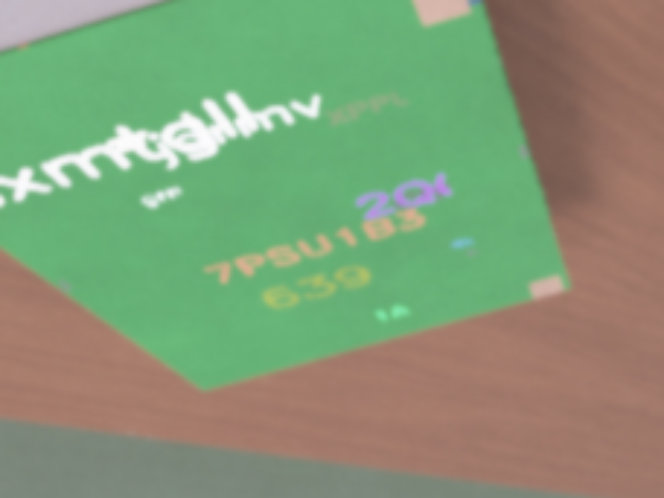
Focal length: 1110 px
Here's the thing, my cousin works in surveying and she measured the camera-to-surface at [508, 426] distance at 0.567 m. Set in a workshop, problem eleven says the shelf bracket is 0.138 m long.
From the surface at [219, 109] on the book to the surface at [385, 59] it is 0.036 m.
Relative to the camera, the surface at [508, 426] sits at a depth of 0.567 m.
